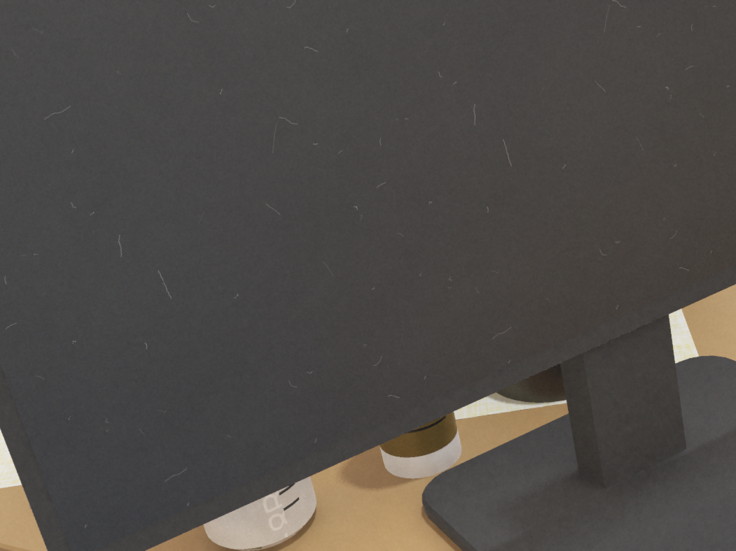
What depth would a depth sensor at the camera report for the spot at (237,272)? 54.7 cm
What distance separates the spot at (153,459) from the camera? 55.6 cm
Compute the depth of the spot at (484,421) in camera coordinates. 79.8 cm
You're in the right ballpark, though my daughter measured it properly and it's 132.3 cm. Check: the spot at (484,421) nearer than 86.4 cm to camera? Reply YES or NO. NO
